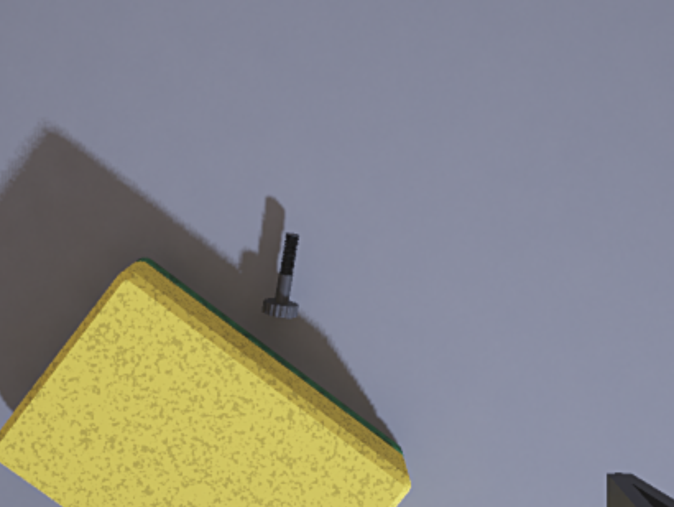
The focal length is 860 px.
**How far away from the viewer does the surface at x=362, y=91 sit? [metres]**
0.228m

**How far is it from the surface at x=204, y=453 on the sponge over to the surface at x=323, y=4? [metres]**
0.119m

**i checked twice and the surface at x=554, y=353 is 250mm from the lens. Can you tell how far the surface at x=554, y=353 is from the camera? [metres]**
0.25m

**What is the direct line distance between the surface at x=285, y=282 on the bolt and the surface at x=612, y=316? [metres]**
0.095m

